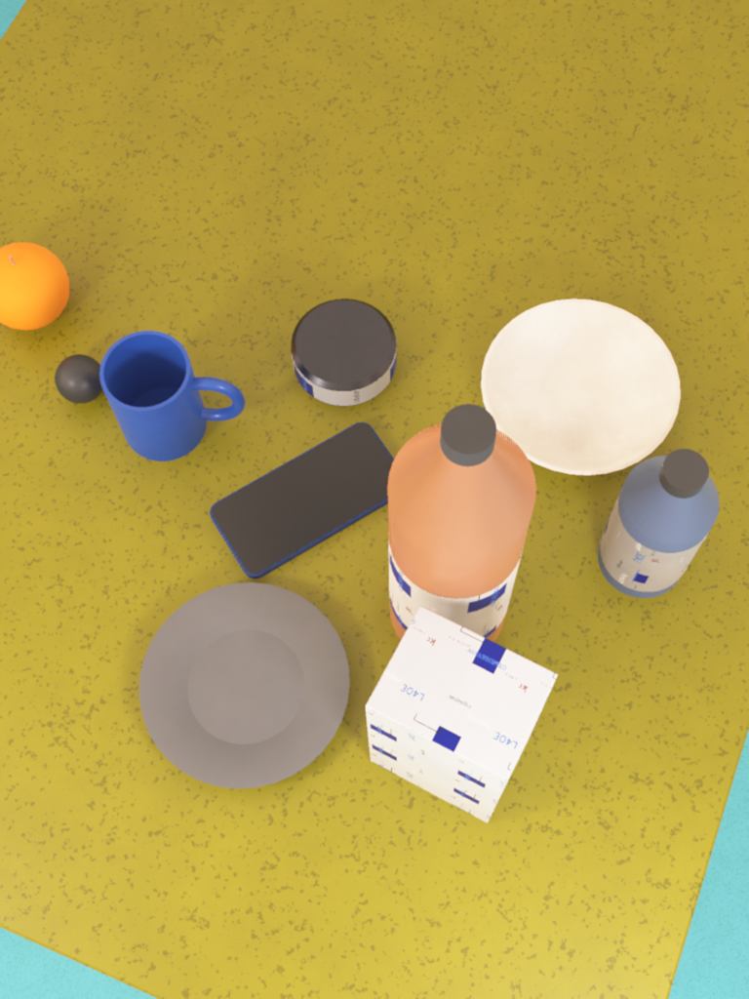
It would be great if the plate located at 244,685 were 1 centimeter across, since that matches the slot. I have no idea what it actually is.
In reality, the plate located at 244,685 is 15 centimeters wide.
